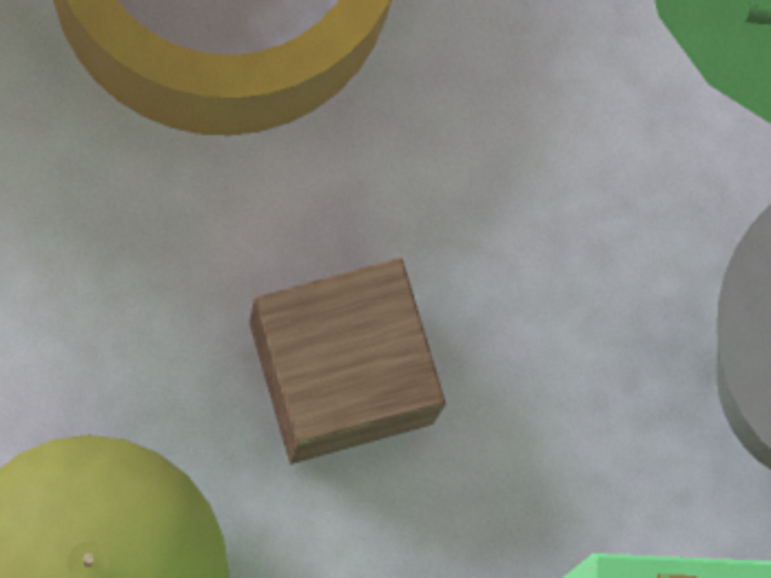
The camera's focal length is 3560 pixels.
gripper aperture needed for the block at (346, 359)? ~4.6 centimetres.
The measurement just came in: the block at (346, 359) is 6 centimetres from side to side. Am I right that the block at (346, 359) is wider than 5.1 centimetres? Yes.
